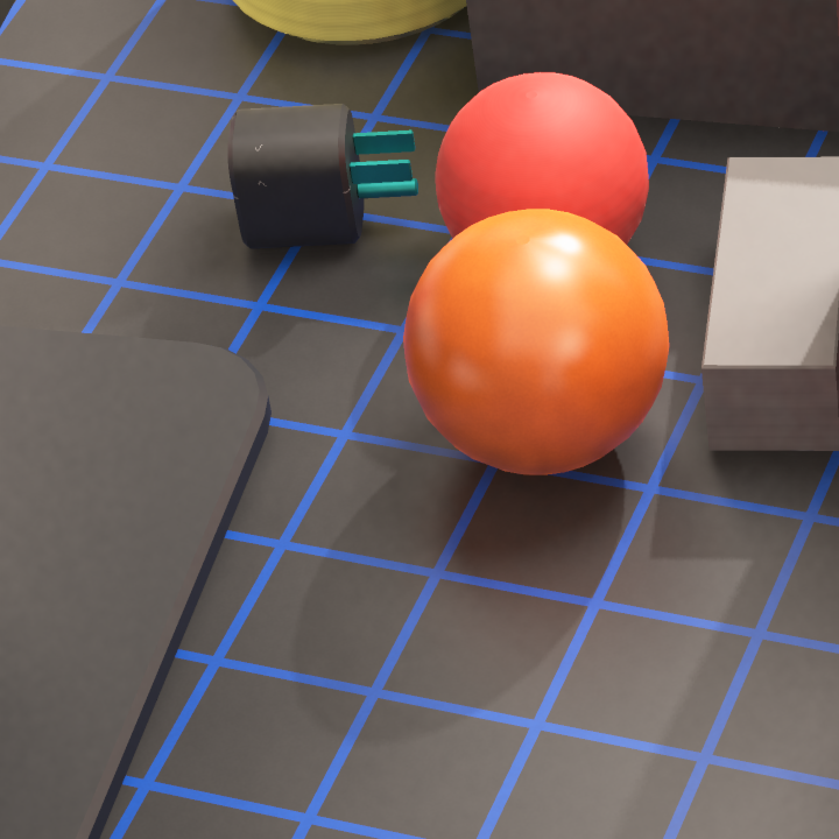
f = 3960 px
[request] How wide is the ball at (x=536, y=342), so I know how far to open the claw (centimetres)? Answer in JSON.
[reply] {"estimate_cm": 6.6}
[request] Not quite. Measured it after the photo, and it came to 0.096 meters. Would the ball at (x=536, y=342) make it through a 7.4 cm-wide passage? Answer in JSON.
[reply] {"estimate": false}
